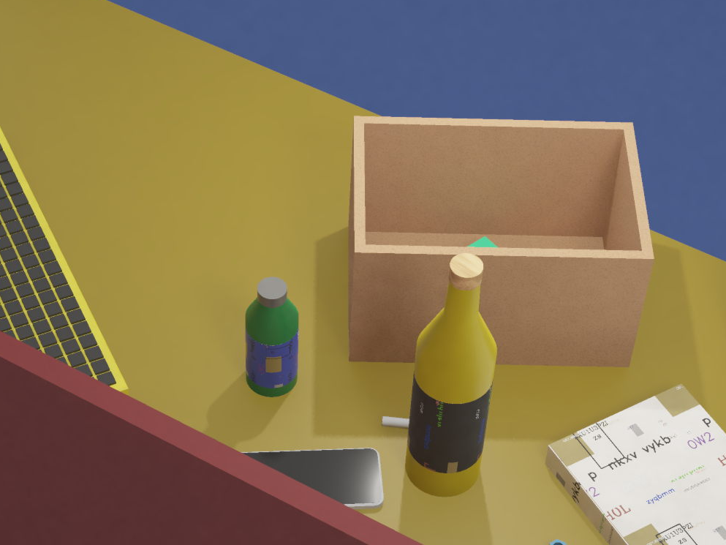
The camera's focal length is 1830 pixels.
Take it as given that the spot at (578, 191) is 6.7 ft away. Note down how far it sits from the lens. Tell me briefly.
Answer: Using the given value, 6.7 ft.
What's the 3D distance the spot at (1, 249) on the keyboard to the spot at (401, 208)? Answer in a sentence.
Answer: I get 1.5 ft.
